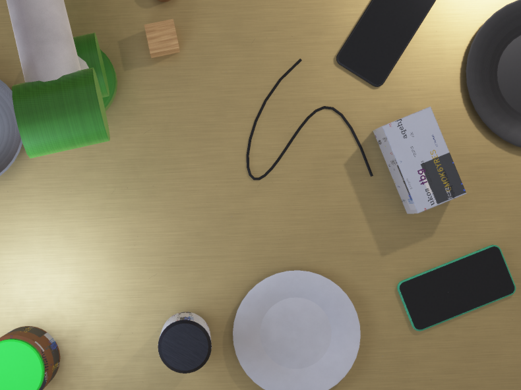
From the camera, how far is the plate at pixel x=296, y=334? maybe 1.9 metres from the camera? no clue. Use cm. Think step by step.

Actual size ≈ 16.8 cm
Edge pixels: (251, 289), (341, 379)
Size in the image = √((341 − 251)² + (379 − 289)²) = 127 px
Focal length ≈ 1090 px
Distance = focal length × actual size / size in the image = 1090 × 16.8 / 127 = 144.2 cm
